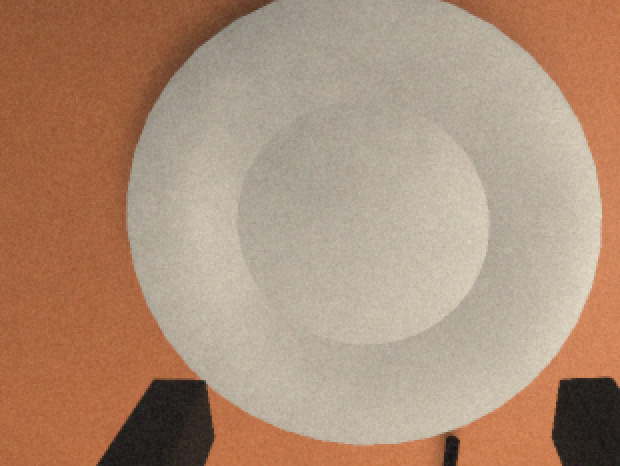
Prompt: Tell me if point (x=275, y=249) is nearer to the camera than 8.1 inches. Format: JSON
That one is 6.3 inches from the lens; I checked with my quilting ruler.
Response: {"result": true}

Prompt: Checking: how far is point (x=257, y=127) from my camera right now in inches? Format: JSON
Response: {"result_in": 5.8}

